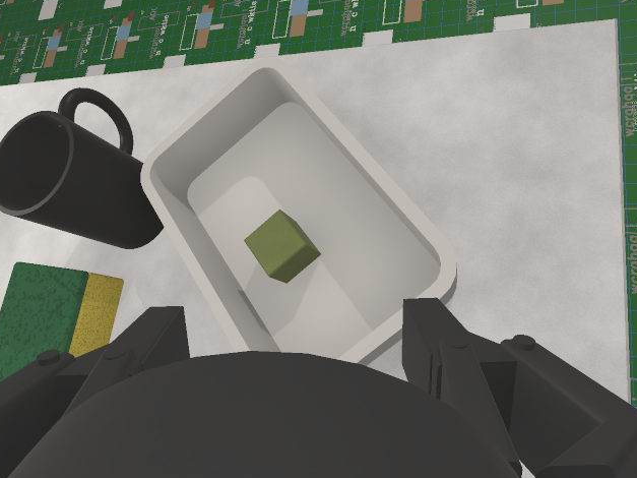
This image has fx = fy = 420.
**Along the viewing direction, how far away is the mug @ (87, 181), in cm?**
26.1 cm

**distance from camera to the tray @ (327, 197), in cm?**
29.2 cm

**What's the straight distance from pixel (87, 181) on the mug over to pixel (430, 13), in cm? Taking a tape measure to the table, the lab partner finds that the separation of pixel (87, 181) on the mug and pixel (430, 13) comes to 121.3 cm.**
121.3 cm

